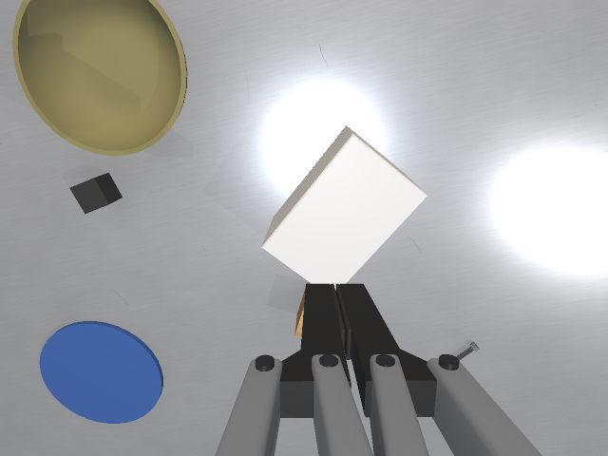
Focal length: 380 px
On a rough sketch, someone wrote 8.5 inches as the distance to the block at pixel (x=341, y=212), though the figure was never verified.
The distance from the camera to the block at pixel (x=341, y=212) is 7.9 inches.
